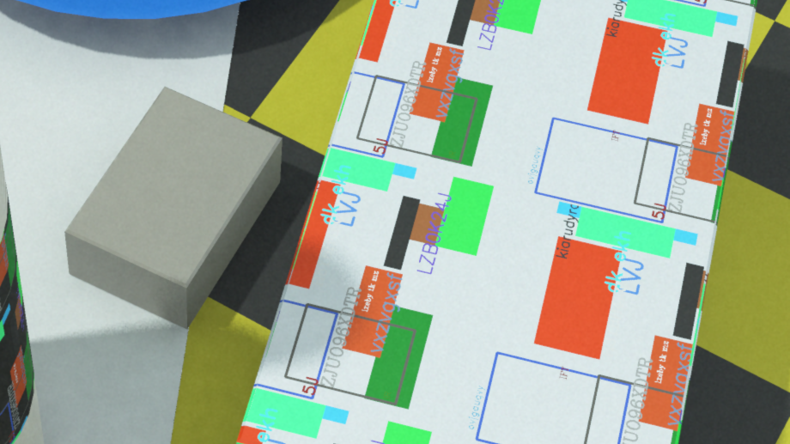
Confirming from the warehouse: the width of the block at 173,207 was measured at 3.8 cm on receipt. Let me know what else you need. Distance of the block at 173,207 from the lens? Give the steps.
Physical size = 3.8 cm (from the question)
Endpoints: (110, 165), (239, 246)
Size in the image = √((239 - 110)² + (246 - 165)²) = 152 px
Focal length ≈ 2070 px
Depth = focal length × physical size / size in the image = 2070 × 3.8 / 152 = 51.8 cm
